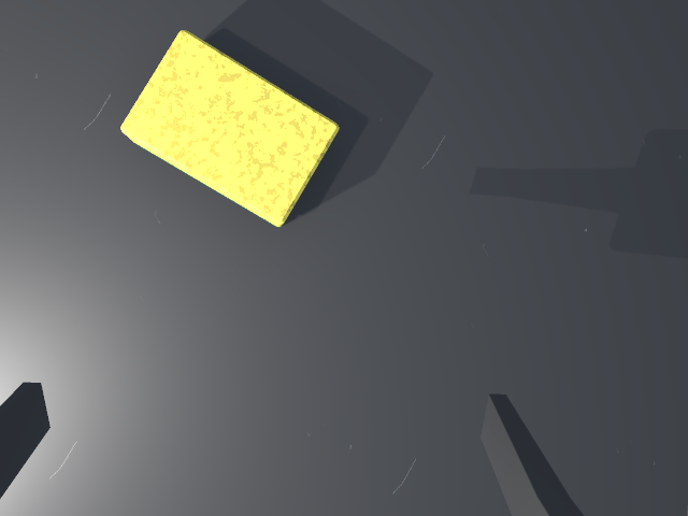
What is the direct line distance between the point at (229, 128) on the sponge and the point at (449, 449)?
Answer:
0.26 metres
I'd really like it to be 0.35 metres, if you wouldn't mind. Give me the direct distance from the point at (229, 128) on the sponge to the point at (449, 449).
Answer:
0.26 metres
